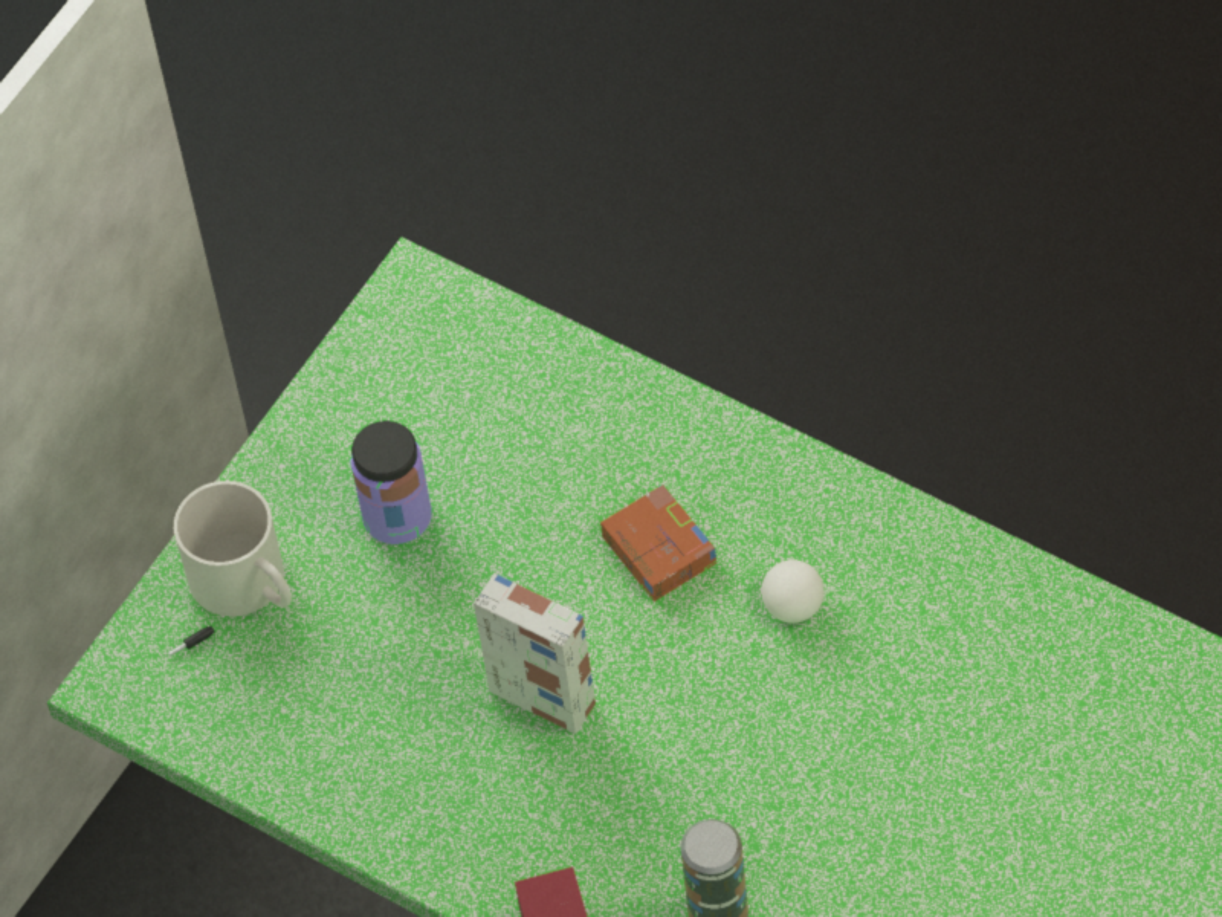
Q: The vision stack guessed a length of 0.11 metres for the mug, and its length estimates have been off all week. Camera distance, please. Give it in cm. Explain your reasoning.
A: Real size ≈ 12.3 cm
Edge pixels: (212, 483), (245, 613)
Size in pixels = √((245 - 212)² + (613 - 483)²) = 134 px
Focal length ≈ 5030 px
Depth = focal length · real size / size in pixels = 5030 · 12.3 / 134 = 461.7 cm
